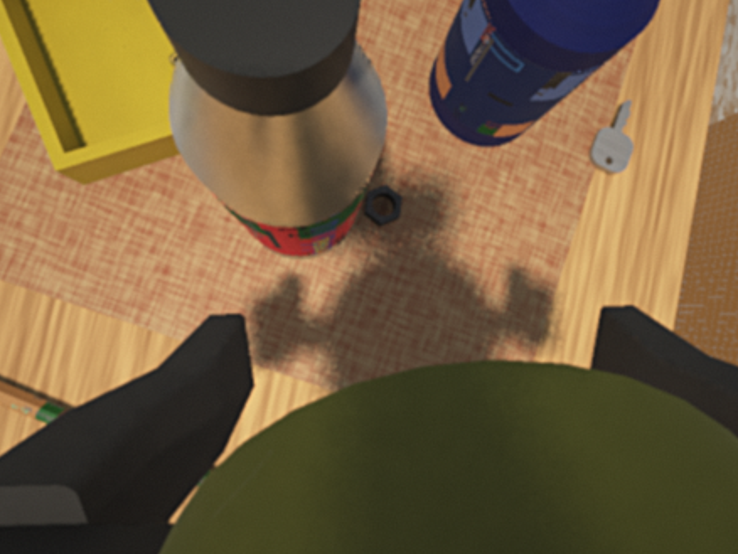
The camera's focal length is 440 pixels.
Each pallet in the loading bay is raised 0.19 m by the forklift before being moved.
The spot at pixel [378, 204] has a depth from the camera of 0.212 m.
